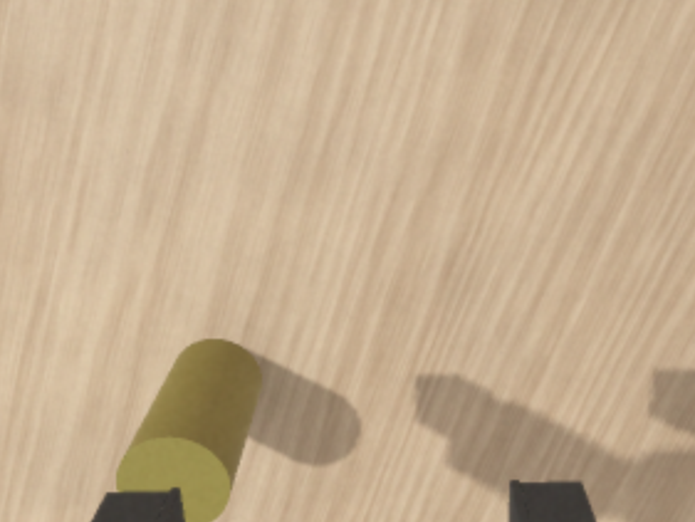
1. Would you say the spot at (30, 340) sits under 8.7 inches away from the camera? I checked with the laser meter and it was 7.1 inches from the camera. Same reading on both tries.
Yes.
